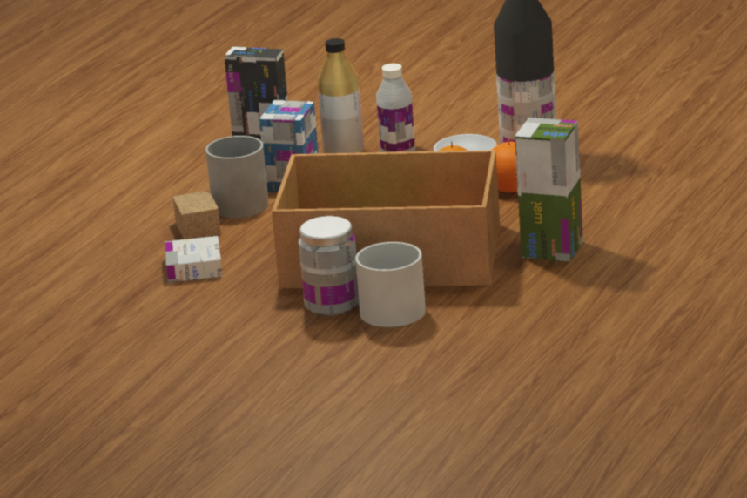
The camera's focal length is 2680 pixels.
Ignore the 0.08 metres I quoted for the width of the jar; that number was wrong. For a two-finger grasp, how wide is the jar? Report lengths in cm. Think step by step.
Depth ≈ 367.2 cm
Edges: (301, 268), (355, 263)
Span in the image = √((355 - 301)² + (268 - 263)²) = 54 px
True span = depth × span in the image / focal length = 367.2 × 54 / 2680 = 7.4 cm
